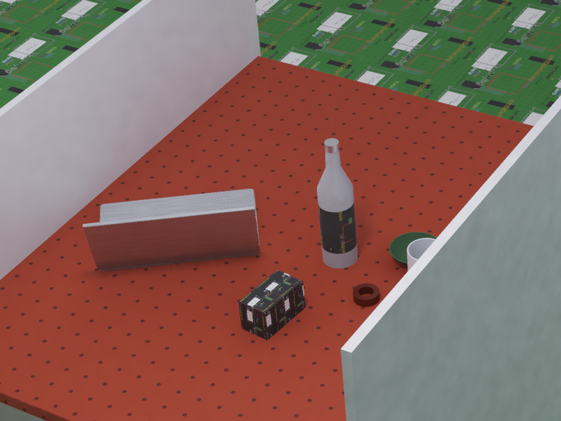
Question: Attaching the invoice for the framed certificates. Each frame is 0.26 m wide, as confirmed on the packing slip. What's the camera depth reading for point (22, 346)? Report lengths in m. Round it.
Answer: 3.5 m.

